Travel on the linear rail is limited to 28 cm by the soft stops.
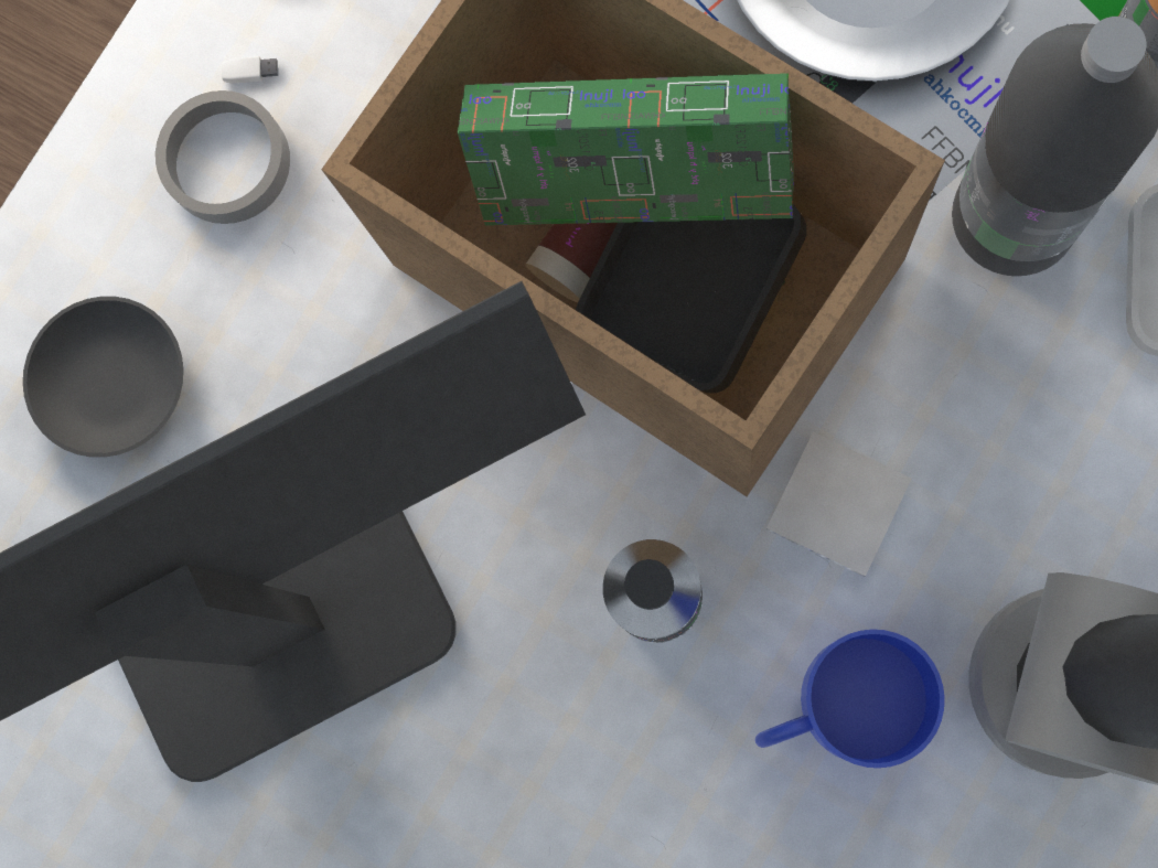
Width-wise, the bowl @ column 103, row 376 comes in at 11.3 cm.
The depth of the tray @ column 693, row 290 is 114.2 cm.
